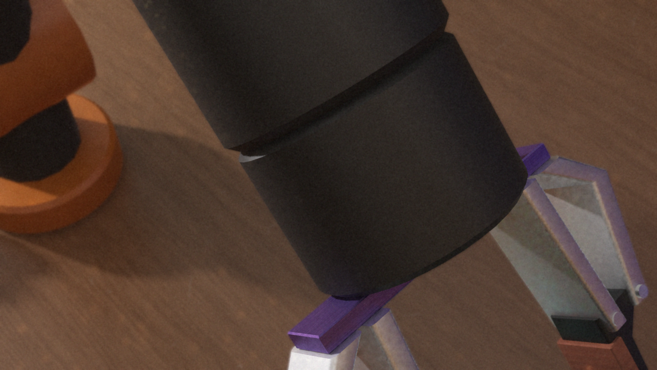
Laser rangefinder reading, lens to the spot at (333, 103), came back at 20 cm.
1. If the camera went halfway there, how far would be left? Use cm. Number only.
10
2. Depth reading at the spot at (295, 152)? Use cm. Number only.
21
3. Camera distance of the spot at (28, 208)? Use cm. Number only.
62
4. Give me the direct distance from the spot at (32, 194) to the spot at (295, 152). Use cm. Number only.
48
